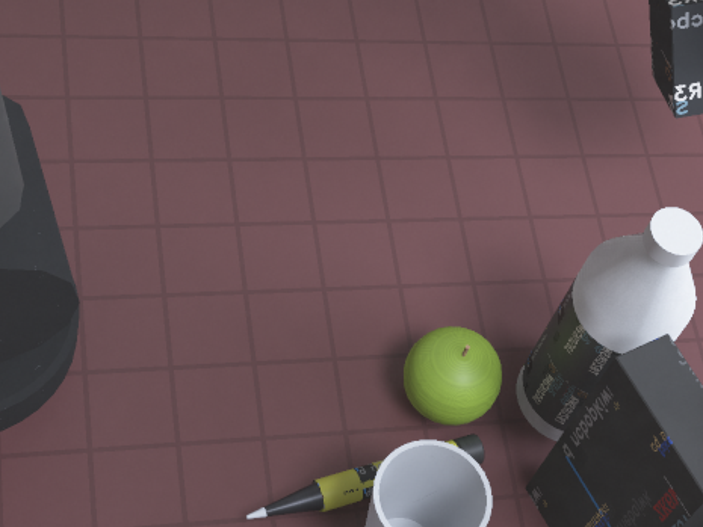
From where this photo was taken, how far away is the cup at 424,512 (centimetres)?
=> 95
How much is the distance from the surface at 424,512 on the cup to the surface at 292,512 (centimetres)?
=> 7.5
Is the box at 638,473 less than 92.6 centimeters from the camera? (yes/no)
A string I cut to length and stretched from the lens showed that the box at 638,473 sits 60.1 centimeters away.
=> yes
